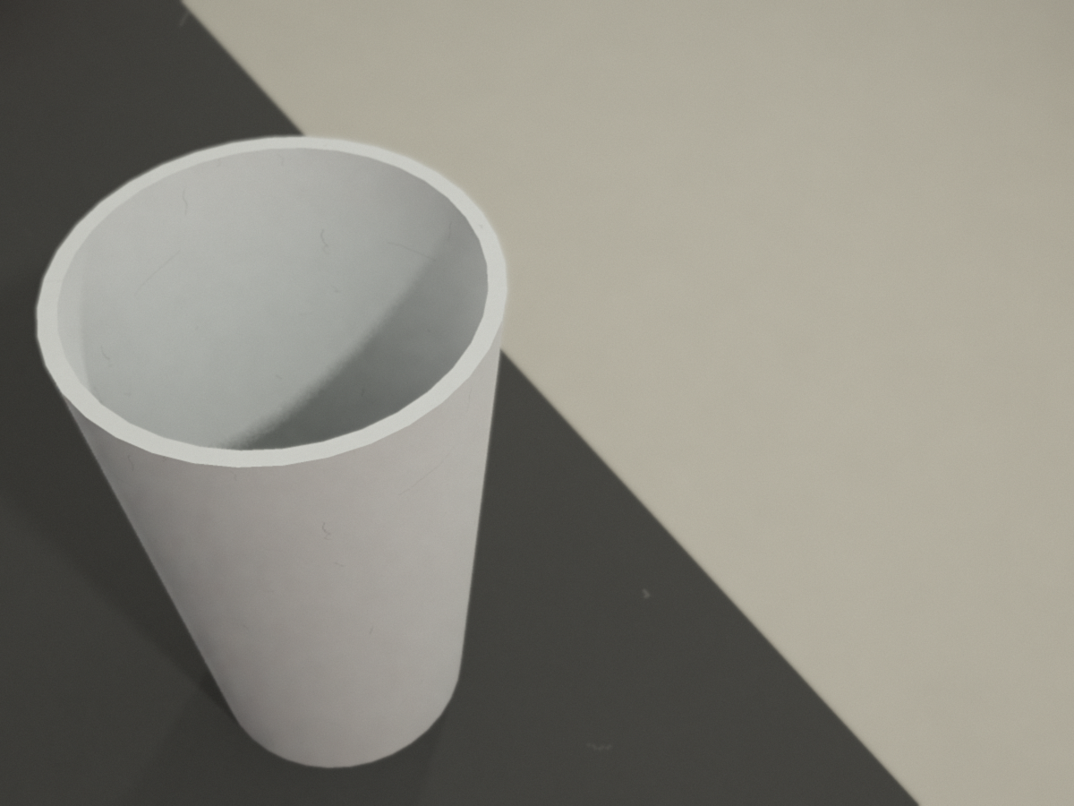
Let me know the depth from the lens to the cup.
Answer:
It's about 28 cm away.
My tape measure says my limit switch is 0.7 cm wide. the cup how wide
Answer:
Looks like 6.9 cm.
